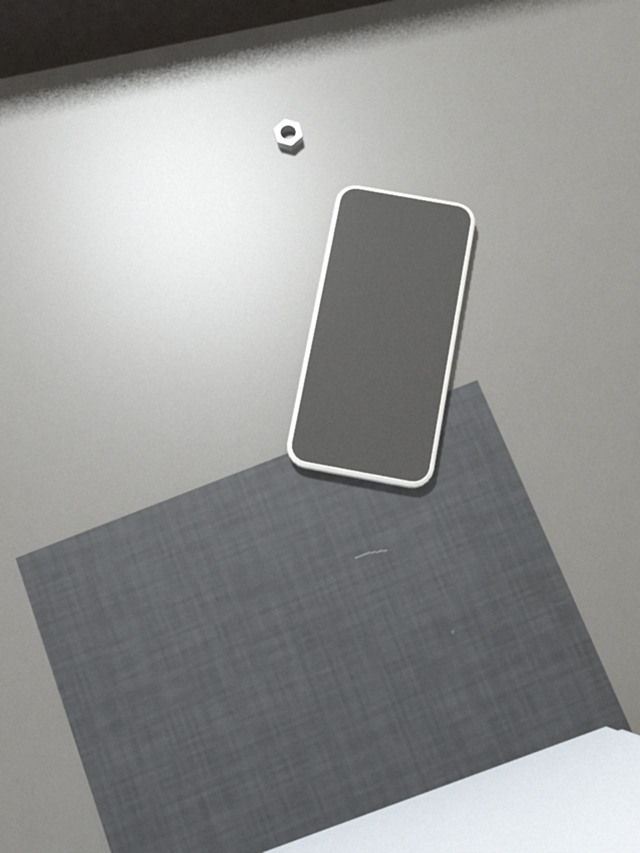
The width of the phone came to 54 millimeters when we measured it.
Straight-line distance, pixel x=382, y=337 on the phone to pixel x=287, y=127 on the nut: 96 millimeters.
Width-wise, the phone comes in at 54 millimeters.
